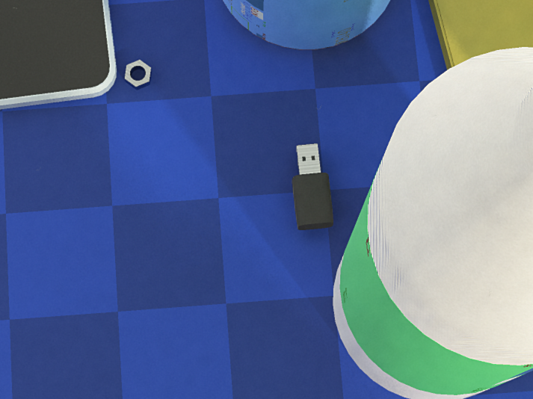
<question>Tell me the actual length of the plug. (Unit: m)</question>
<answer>0.032 meters</answer>
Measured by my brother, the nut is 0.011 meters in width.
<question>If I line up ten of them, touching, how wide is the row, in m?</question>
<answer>0.11 meters</answer>
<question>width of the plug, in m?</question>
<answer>0.014 meters</answer>
